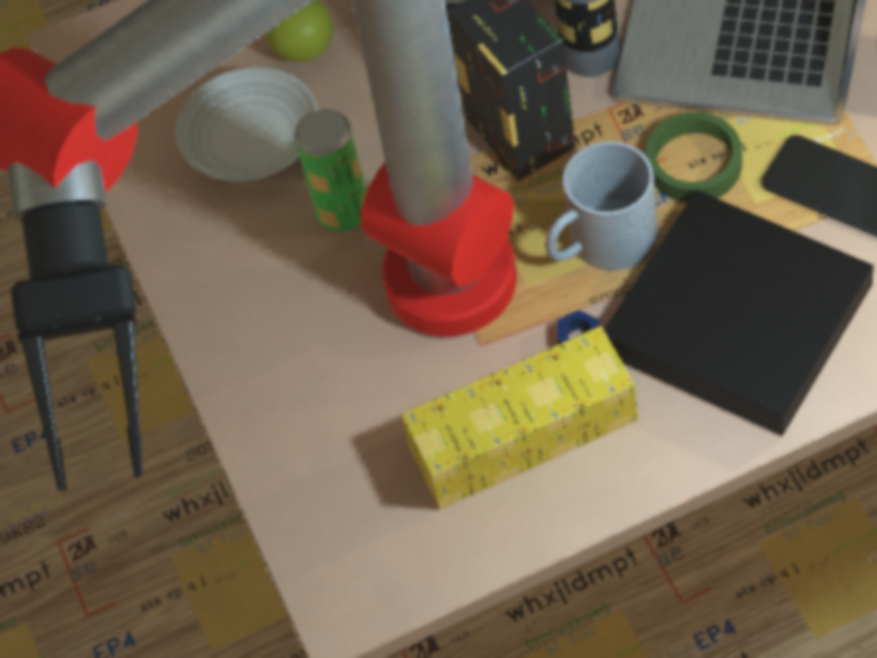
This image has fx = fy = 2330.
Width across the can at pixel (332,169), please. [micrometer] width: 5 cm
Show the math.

True span = 5.0 cm (from the question)
There's nothing to calculate: the width is 5.0 cm.
